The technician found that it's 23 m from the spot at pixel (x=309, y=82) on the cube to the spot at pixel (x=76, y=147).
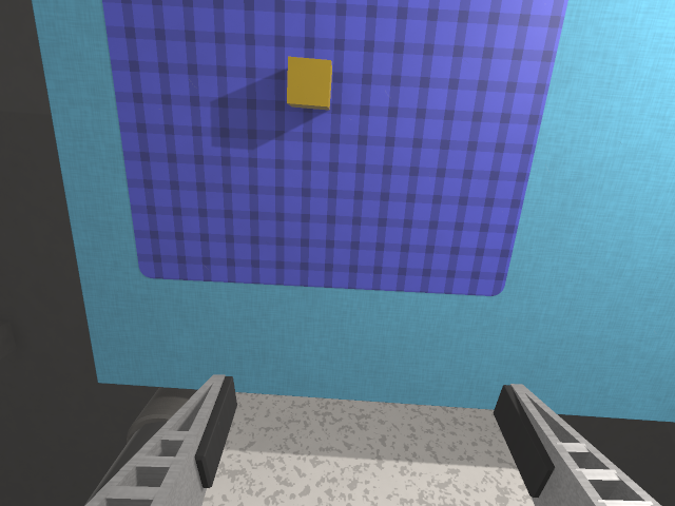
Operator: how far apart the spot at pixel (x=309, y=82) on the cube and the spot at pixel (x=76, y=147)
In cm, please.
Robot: 23 m can't be right. It looks like about 22.6 cm.
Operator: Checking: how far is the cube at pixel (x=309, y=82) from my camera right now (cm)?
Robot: 26.6 cm
